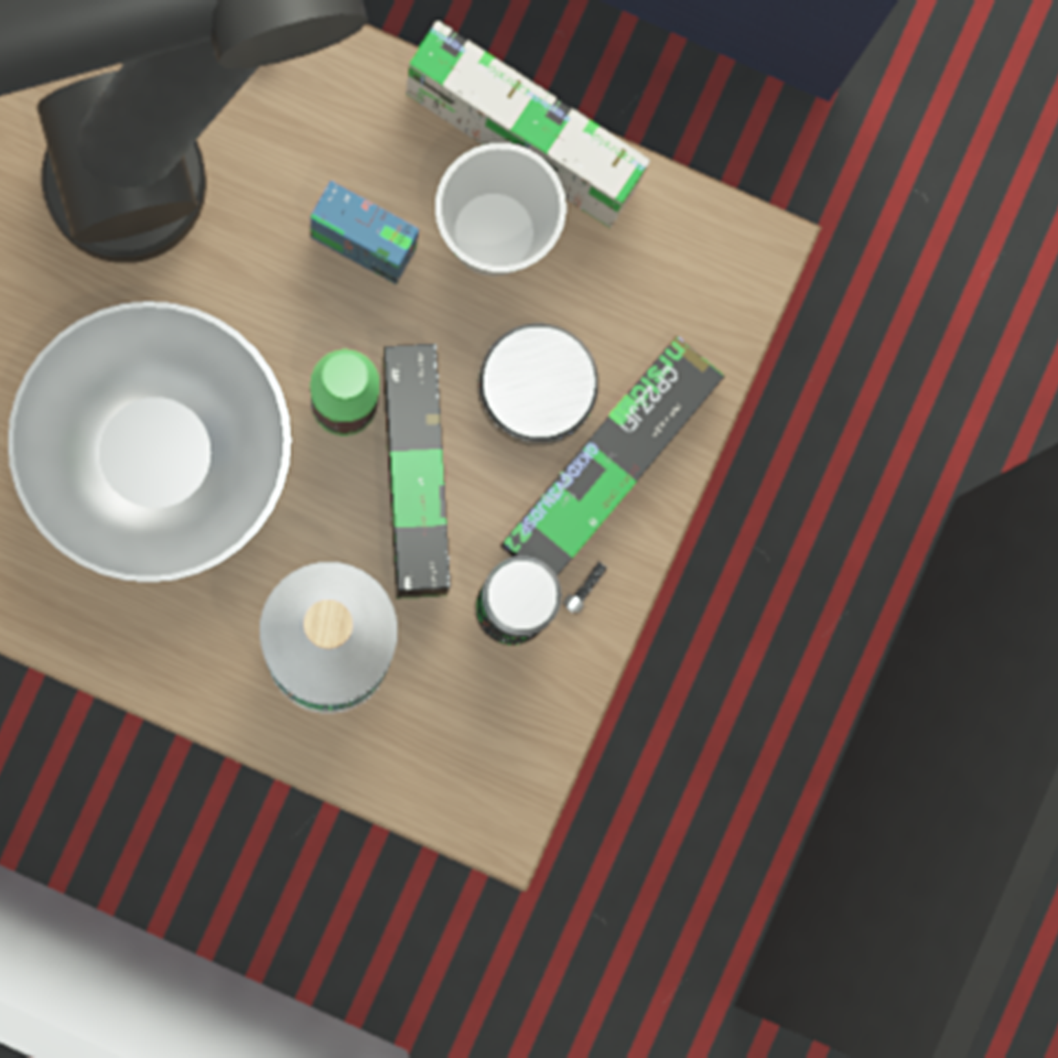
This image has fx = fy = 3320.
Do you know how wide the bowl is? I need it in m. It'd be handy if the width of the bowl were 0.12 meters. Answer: 0.19
